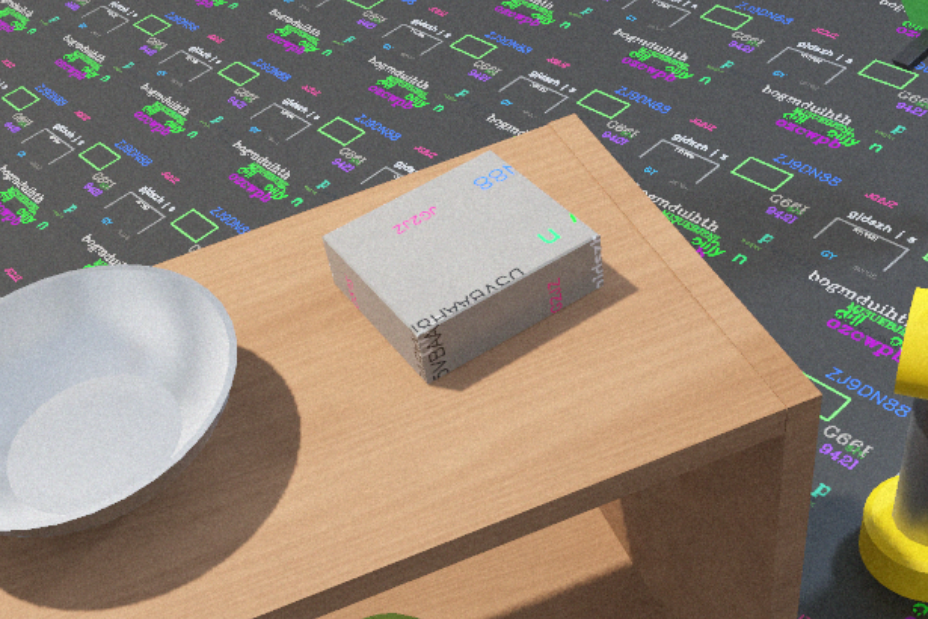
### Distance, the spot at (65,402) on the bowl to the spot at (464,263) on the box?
I'd say 16.7 cm.

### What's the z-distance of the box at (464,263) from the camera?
Maybe 46 cm.

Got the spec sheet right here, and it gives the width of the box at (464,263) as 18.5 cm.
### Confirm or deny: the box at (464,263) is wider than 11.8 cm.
Yep.

